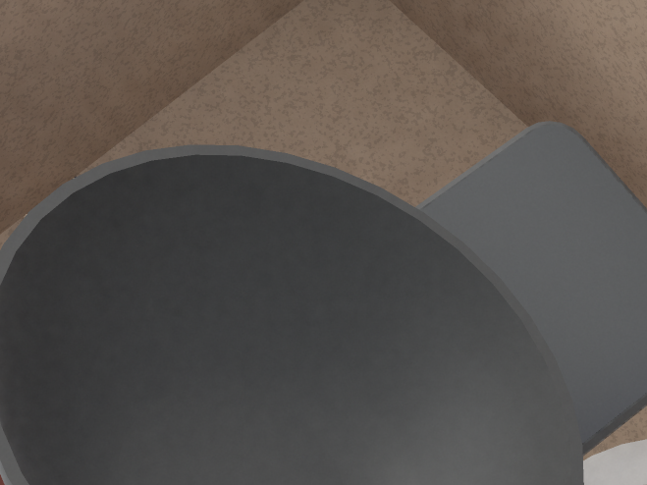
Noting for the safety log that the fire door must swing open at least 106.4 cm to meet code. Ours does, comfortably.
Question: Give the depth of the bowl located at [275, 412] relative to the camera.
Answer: Approximately 46.8 cm

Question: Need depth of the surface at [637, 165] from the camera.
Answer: Approximately 56.1 cm

